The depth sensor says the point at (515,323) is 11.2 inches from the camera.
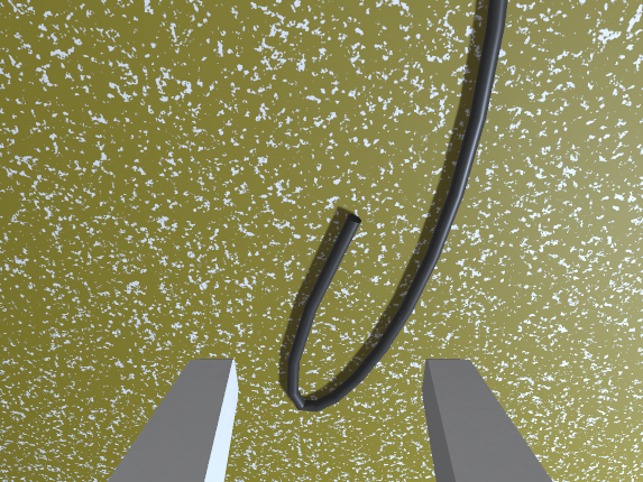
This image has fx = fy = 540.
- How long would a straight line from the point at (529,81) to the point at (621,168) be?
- 2.4 inches
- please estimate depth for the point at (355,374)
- 11.9 inches
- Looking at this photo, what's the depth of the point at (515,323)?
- 11.2 inches
